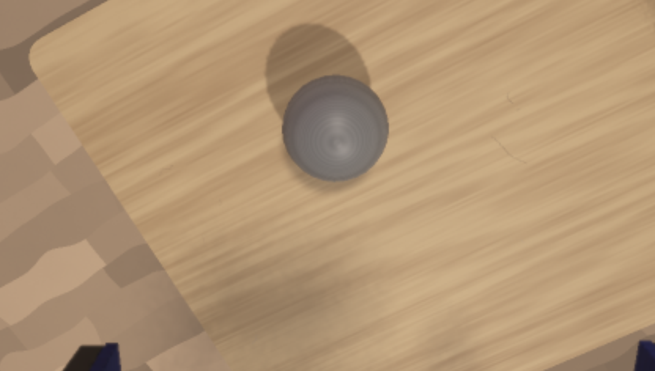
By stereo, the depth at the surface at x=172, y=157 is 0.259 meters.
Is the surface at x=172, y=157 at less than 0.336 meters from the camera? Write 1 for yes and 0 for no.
1
